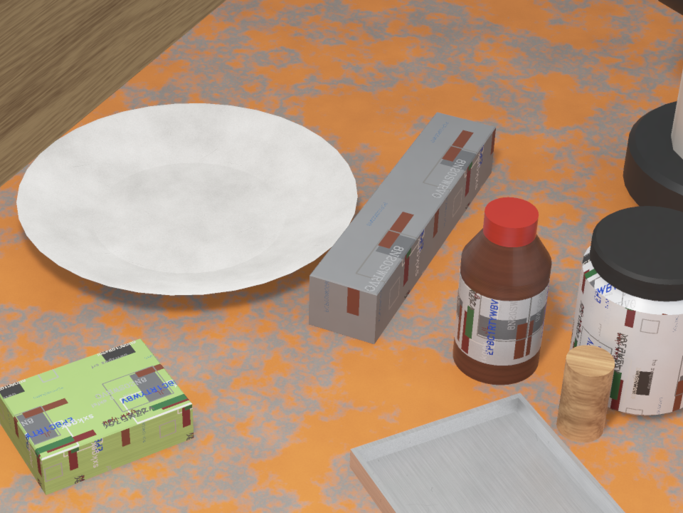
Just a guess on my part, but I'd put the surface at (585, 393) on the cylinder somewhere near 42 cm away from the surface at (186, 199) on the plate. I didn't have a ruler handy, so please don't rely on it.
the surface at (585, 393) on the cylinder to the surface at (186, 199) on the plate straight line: 32.6 cm
